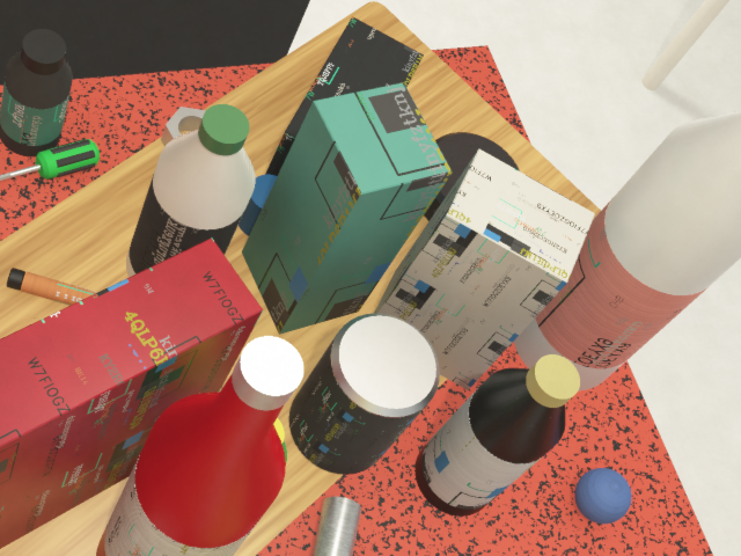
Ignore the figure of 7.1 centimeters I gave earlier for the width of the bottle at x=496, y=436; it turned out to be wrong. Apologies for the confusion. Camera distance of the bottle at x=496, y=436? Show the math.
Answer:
Physical size ≈ 5.8 cm
Edges: (467, 400), (532, 464)
Apparent size = sqrt((532 - 467)^2 + (464 - 400)^2) = 91 px
Focal length ≈ 1330 px
Distance from the camera = focal length * physical size / apparent size = 1330 * 5.8 / 91 = 84.8 cm
